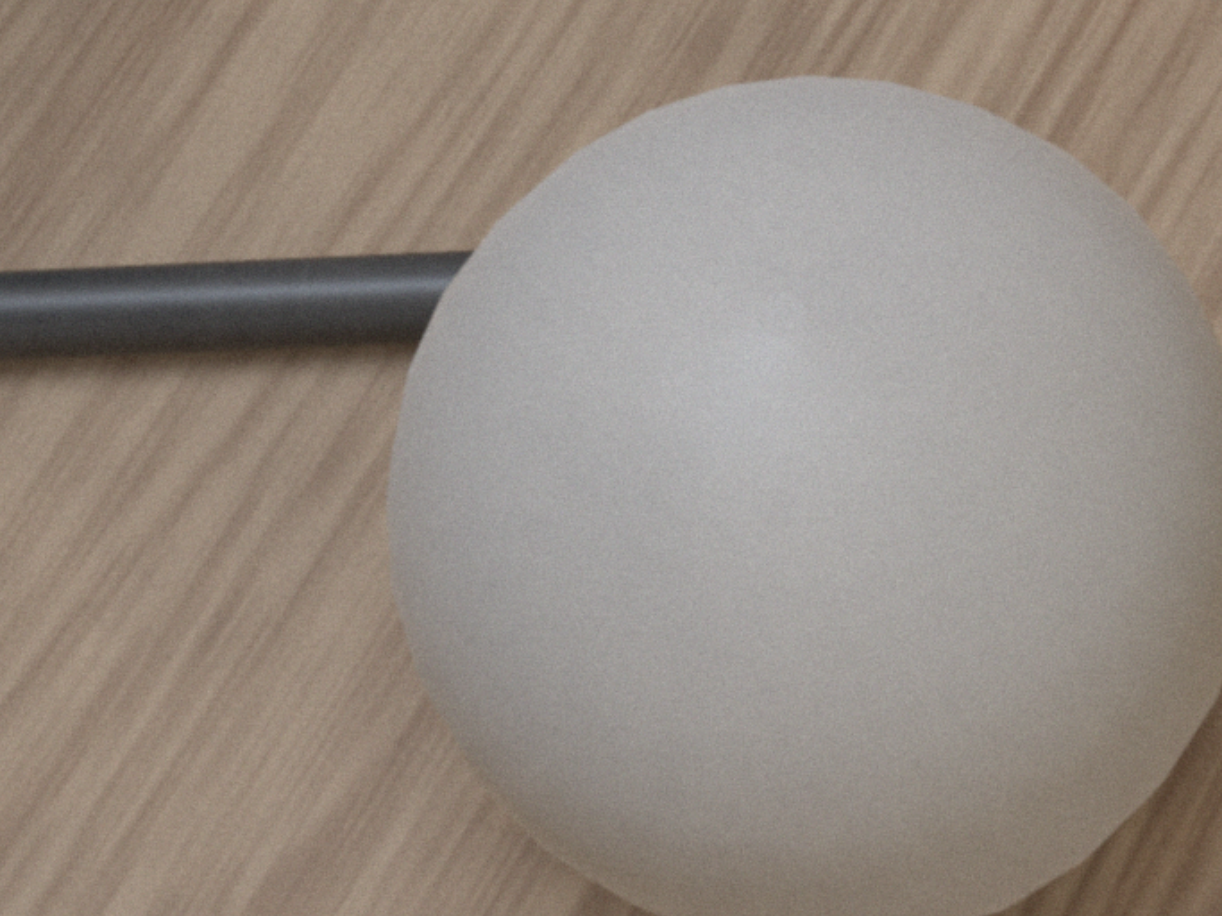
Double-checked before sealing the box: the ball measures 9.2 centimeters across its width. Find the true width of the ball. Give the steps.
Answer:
True span = 9.2 cm (your figure)
Answer: 9.2 cm
